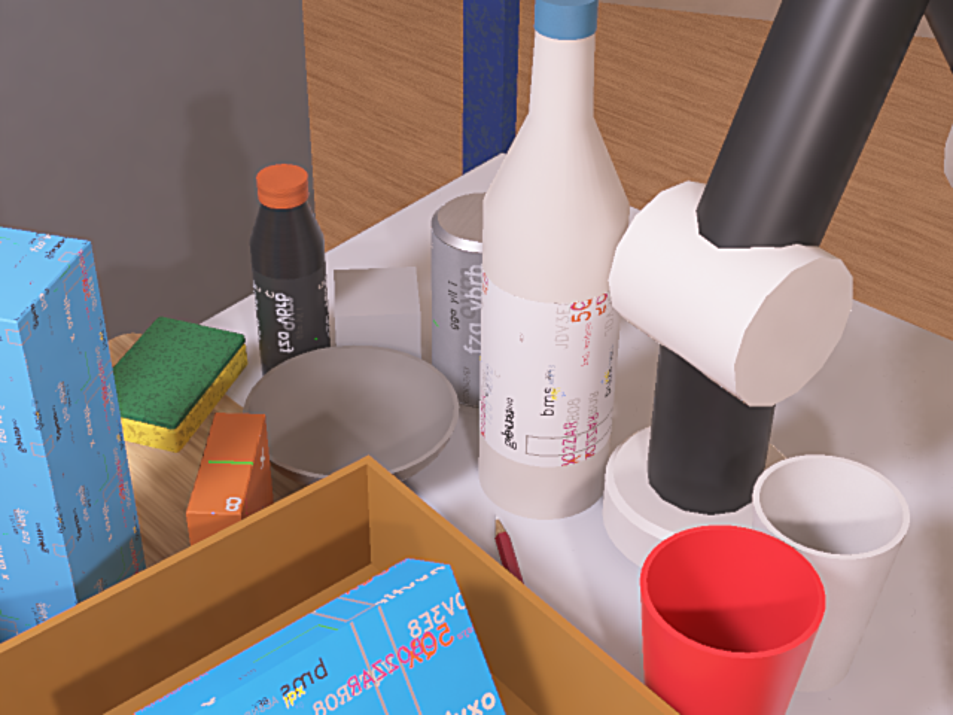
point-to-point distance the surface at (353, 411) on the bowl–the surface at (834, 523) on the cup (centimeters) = 31.1
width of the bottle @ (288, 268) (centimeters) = 4.4
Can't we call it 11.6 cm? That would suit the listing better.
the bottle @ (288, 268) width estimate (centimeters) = 4.4
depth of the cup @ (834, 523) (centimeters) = 74.3
